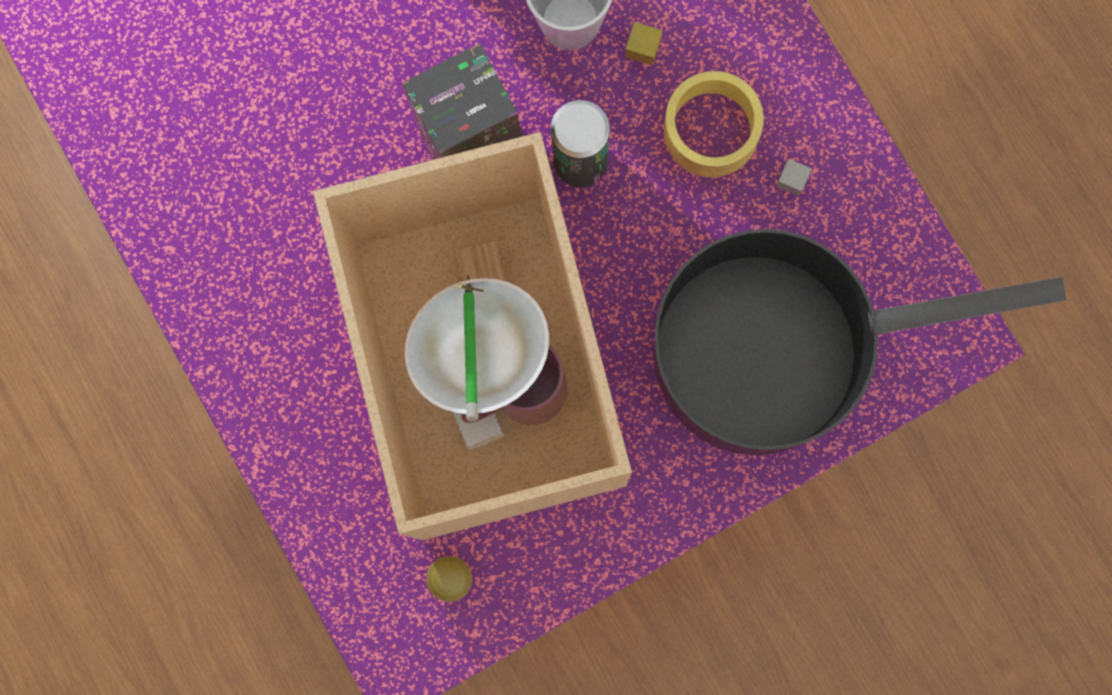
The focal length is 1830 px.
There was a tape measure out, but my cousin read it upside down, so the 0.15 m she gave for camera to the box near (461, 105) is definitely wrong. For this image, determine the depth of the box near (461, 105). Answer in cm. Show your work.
Real span: about 8.1 cm
Edges: (420, 131), (503, 88)
Apparent span = sqrt((503 - 420)^2 + (131 - 88)^2) = 93 px
Distance = focal length * real span / apparent span = 1830 * 8.1 / 93 = 159.4 cm
